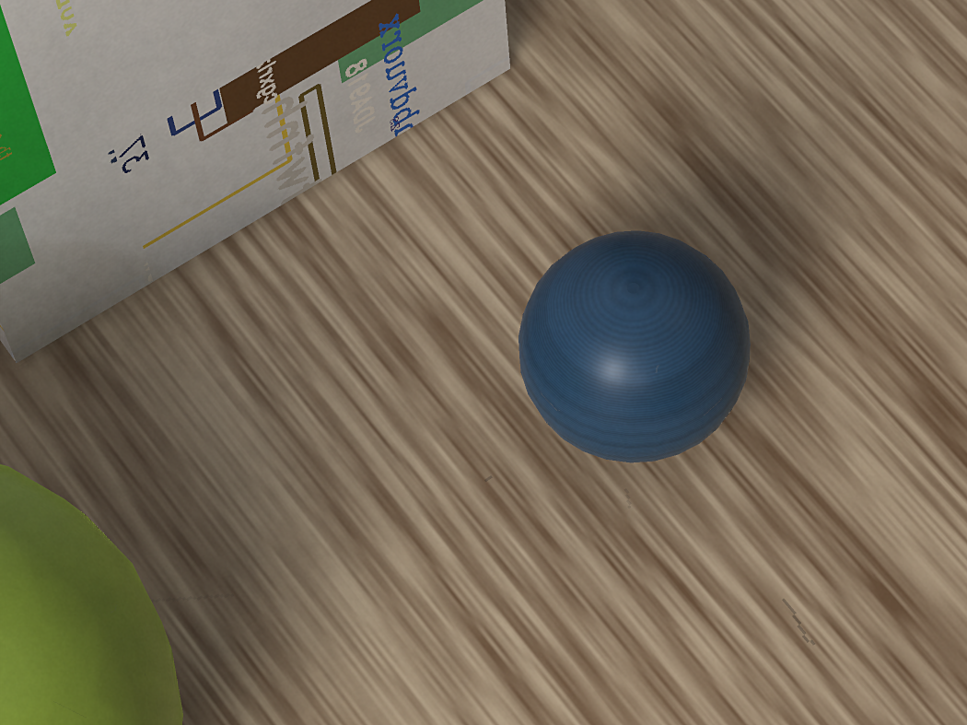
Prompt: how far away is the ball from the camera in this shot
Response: Roughly 41.4 cm.

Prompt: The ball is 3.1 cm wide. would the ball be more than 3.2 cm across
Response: No.

